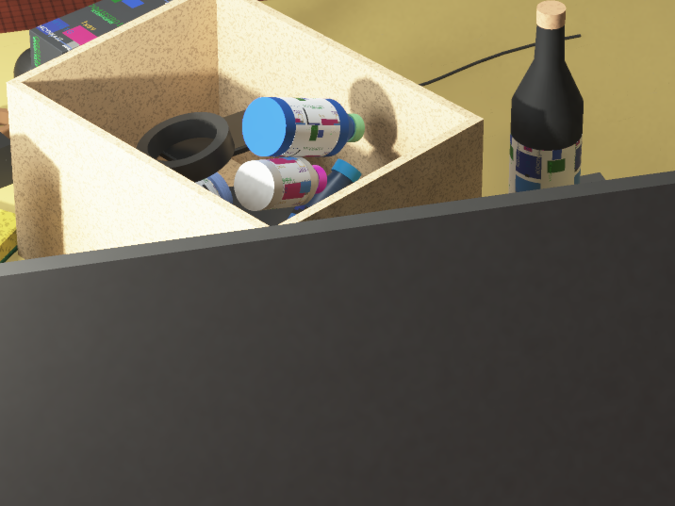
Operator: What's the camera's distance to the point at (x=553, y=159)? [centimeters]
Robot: approximately 354cm
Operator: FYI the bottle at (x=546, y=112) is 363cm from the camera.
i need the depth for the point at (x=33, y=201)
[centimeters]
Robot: approximately 369cm
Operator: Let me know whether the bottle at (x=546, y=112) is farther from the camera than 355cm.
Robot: yes
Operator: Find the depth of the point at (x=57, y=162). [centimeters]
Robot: approximately 363cm
